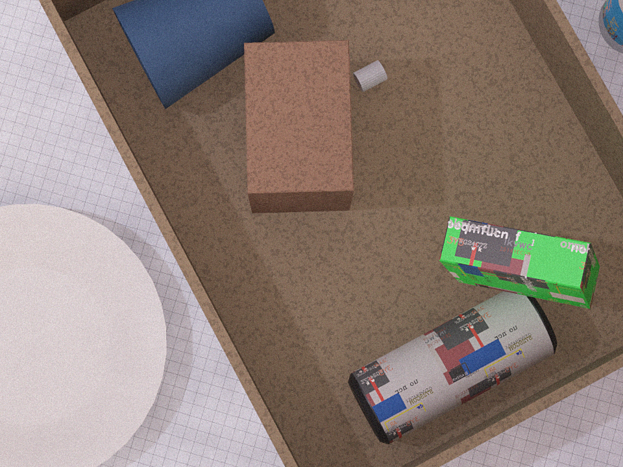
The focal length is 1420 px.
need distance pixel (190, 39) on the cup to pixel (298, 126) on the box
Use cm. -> About 9.7 centimeters.
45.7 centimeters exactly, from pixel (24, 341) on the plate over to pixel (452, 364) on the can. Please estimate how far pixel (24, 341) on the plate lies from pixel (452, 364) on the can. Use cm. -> 45.7 centimeters.
